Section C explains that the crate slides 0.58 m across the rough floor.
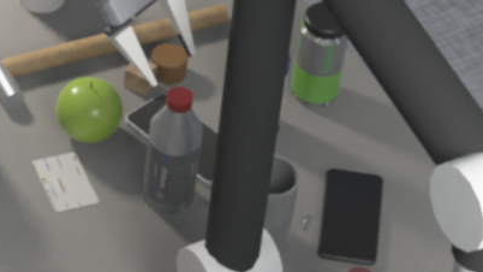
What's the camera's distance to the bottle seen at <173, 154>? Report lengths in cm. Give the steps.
True size: about 5.8 cm
Edge pixels: (148, 147), (198, 153)
Size in pixels = sqrt((198 - 148)^2 + (153 - 147)^2) = 50 px
Focal length: about 2230 px
Distance = focal length * true size / size in pixels = 2230 * 5.8 / 50 = 258.7 cm
